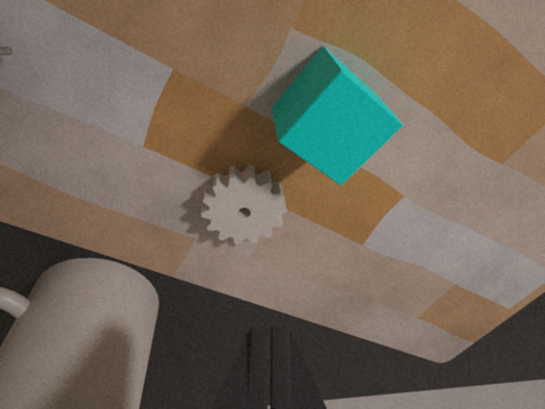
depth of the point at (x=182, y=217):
20 centimeters.
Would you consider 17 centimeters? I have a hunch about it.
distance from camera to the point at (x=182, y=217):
20 centimeters.
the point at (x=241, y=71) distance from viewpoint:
16 centimeters.
